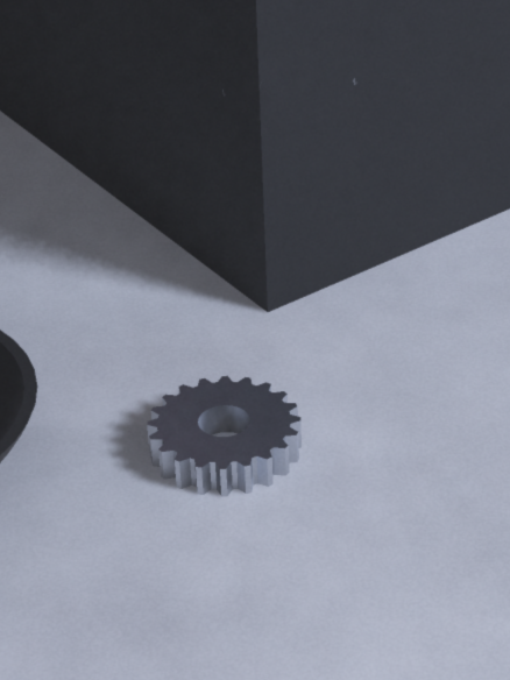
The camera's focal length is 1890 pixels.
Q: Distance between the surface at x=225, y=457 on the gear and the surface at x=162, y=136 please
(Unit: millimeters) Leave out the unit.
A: 110
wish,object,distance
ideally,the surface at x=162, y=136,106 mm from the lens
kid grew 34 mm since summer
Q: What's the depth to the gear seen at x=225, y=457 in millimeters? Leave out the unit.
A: 425
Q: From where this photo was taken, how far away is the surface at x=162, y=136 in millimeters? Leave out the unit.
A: 499
